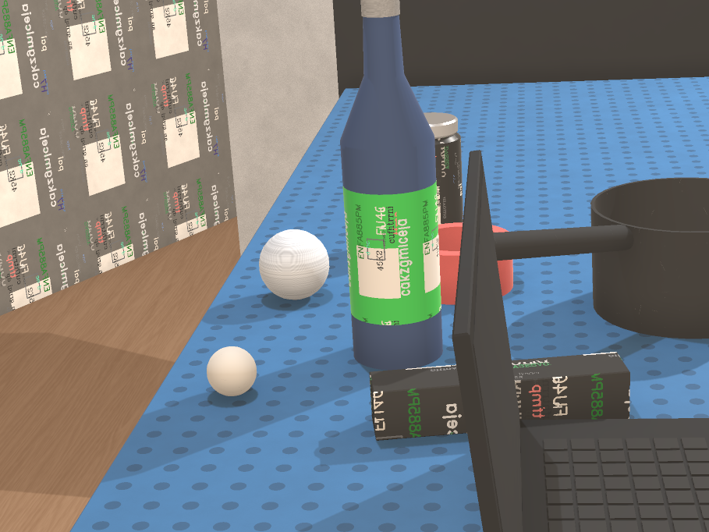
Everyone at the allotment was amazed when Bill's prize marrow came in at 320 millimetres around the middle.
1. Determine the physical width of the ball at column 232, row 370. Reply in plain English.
Maybe 39 millimetres.
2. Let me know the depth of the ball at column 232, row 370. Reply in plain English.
The camera is 1042 millimetres from the ball at column 232, row 370.
